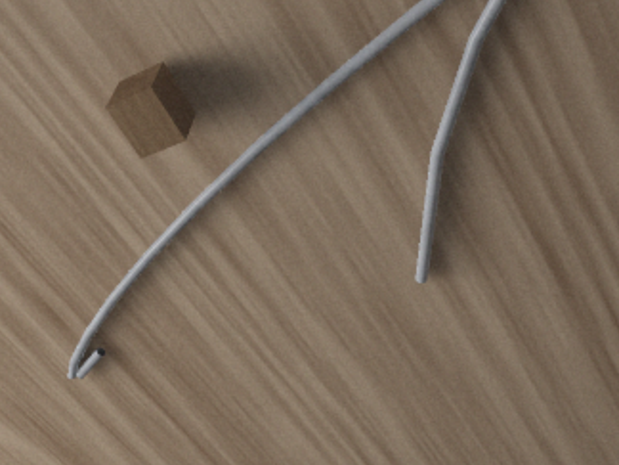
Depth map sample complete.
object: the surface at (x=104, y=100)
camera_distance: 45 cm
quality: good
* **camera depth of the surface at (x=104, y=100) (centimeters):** 45
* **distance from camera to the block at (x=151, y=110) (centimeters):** 42
